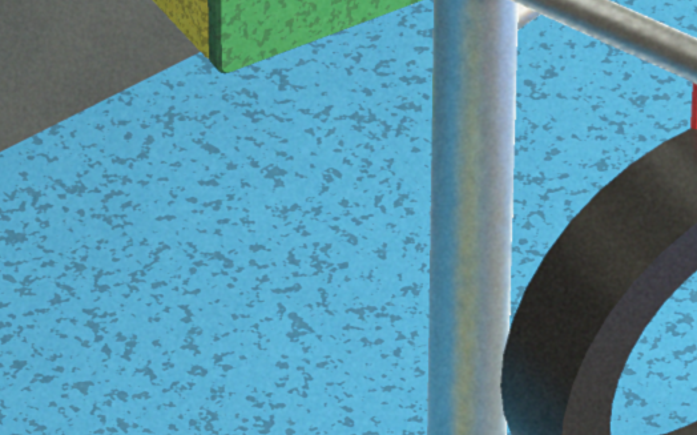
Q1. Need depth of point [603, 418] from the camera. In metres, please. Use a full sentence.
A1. In camera coordinates, point [603, 418] has a depth of 1.25 metres.

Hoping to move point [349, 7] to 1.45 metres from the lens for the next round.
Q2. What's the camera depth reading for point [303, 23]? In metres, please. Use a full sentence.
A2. Point [303, 23] has a depth from the camera of 1.46 metres.

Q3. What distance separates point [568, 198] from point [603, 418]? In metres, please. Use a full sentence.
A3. The distance from point [568, 198] to point [603, 418] is 0.41 metres.

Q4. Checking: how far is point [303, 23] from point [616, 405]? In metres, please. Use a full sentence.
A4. Going straight from point [303, 23] to point [616, 405] covers 0.19 metres.

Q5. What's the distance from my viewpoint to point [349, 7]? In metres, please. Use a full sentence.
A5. Point [349, 7] sits 1.46 metres from the camera.

